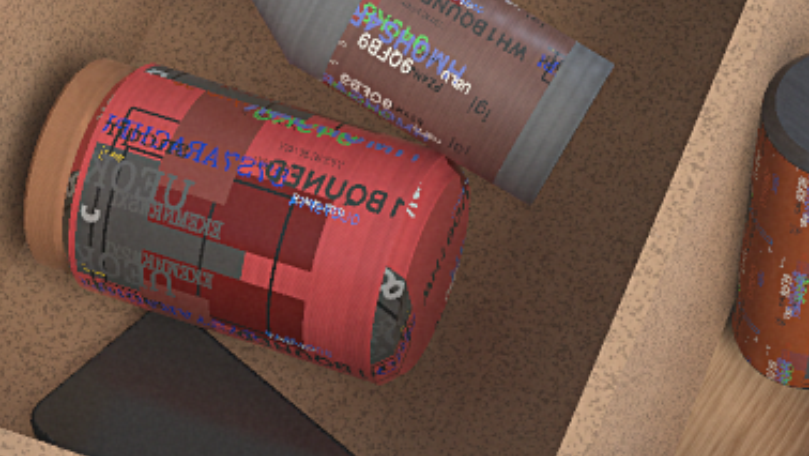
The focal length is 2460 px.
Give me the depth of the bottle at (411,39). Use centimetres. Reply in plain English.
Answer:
Seen from the camera, the bottle at (411,39) lies at a depth of 80.7 centimeters.
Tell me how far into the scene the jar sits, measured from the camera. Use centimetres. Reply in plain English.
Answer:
The camera sees the jar at a depth of 82 centimeters.
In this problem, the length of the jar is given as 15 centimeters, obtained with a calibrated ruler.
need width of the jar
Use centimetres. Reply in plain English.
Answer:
The true width of the jar is 8.1 centimeters.
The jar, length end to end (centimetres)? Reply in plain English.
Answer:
Along its longest axis, the jar measures 15 centimeters.
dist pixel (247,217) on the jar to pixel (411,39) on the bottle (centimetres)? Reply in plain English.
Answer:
Measured point to point, pixel (247,217) on the jar and pixel (411,39) on the bottle are 8.1 centimeters apart.
